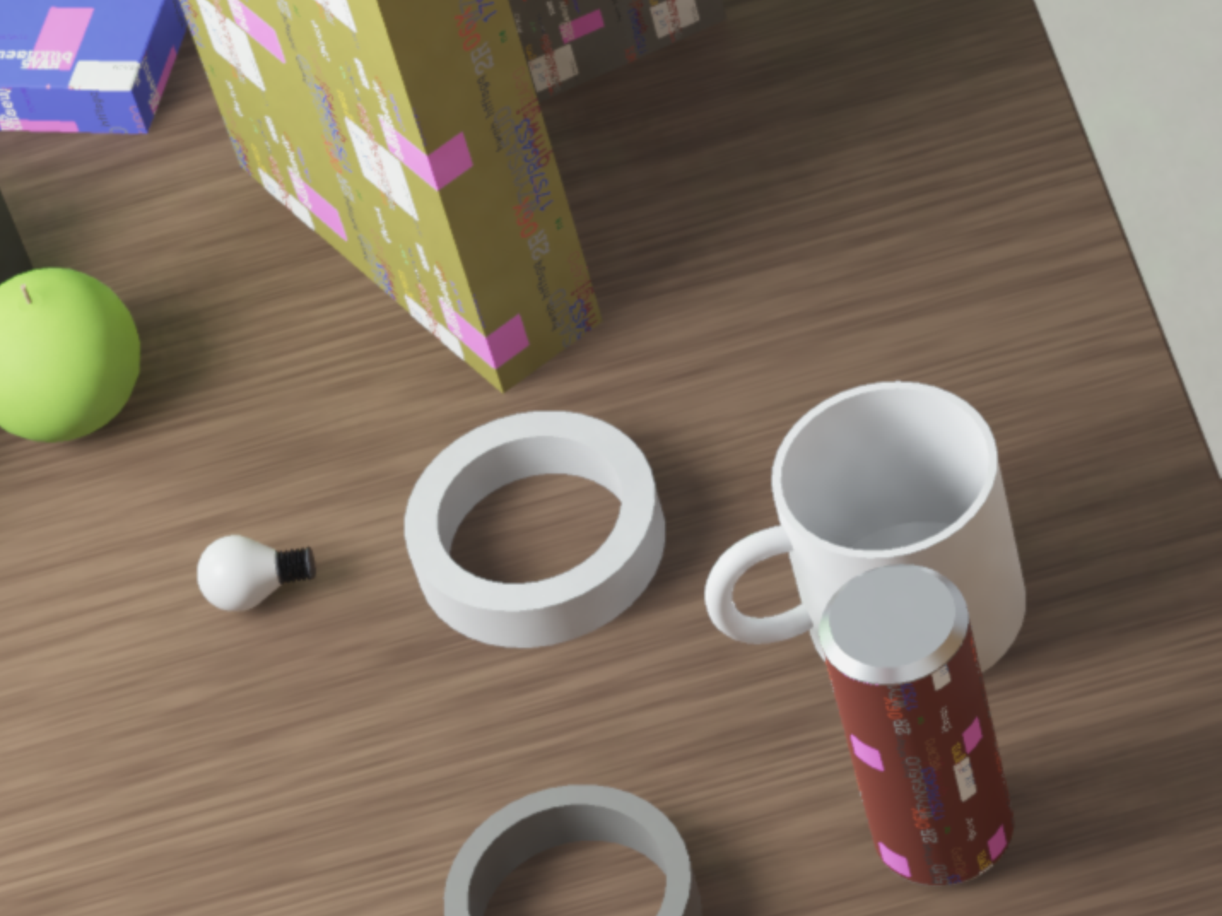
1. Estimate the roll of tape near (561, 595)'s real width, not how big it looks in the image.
Approx. 0.1 m
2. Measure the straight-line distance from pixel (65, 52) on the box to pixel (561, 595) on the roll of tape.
Approx. 0.41 m
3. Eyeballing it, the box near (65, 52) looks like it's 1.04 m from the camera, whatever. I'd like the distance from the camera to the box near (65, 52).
Approx. 2.11 m
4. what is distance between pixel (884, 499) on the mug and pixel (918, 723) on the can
Approx. 0.19 m
